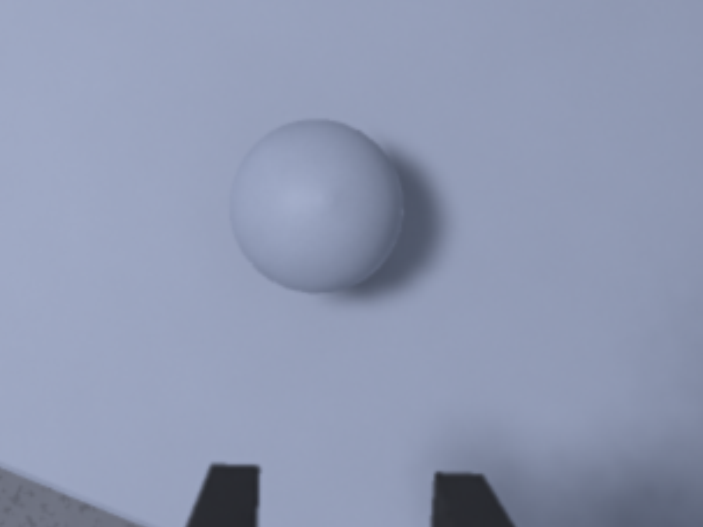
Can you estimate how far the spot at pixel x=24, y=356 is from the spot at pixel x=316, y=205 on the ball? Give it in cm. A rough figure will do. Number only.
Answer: 10
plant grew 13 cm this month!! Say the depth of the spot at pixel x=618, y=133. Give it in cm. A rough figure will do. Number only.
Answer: 30
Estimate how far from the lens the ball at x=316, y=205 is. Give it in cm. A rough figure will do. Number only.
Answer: 24
